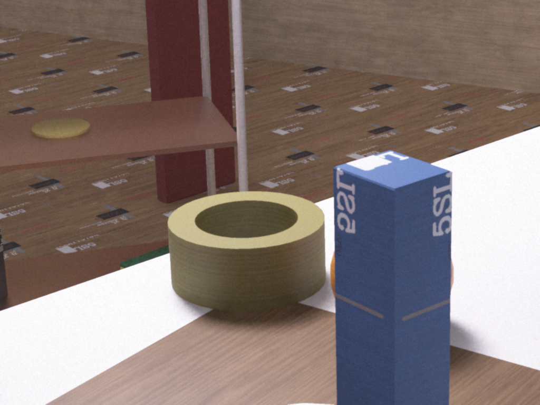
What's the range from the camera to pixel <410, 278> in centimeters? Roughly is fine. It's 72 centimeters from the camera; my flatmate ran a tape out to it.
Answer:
The stated value is 72 centimeters.
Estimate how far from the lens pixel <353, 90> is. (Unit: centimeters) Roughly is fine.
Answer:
The camera is 398 centimeters from pixel <353, 90>.
